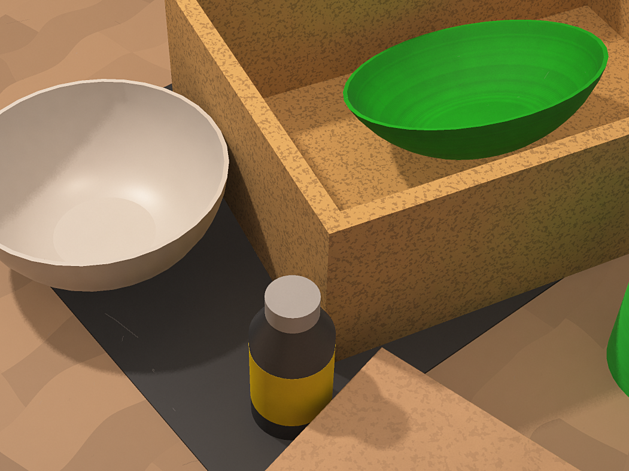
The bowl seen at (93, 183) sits 79 centimeters from the camera.
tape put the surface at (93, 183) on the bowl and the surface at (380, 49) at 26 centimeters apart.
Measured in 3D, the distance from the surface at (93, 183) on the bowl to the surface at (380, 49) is 26 centimeters.
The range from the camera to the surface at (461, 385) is 71 centimeters.
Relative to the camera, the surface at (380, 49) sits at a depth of 91 centimeters.
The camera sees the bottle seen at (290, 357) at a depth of 62 centimeters.
